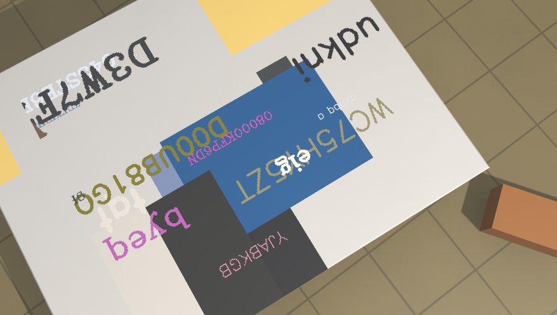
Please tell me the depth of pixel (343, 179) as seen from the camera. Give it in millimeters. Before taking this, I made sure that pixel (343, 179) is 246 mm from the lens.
246 mm
